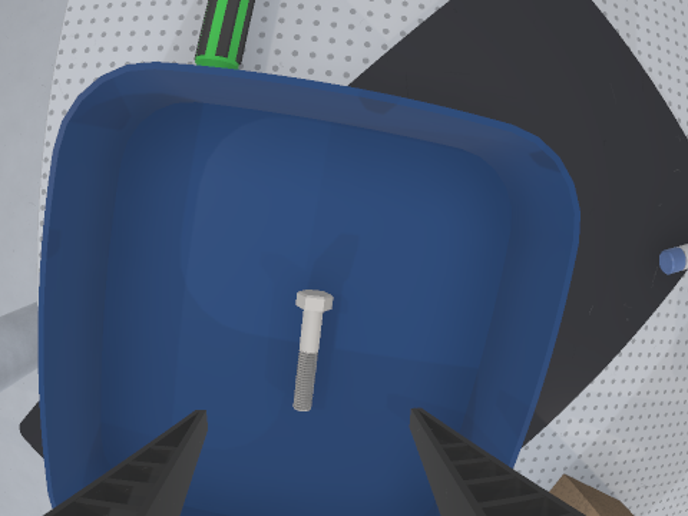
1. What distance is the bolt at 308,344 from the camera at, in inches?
~8.8 inches
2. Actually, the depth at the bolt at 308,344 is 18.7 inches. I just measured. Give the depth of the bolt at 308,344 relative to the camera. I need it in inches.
18.7 inches
